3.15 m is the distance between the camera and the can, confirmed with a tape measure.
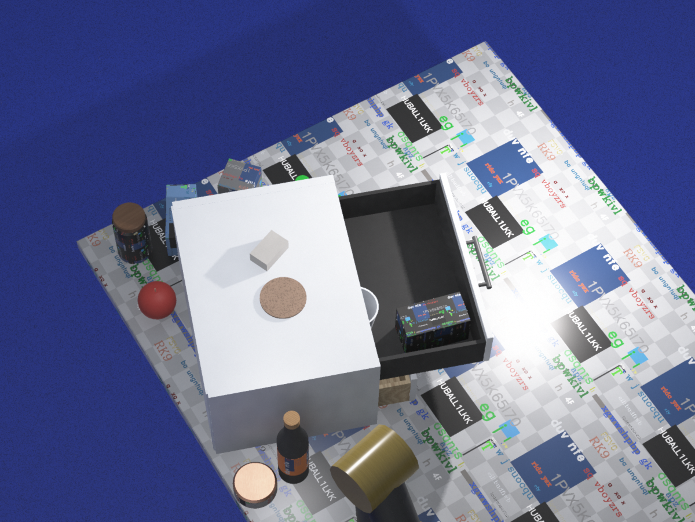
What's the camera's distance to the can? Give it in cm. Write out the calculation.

Depth = 315.0 cm, as given
No estimate is needed, so the answer is 315.0 cm.
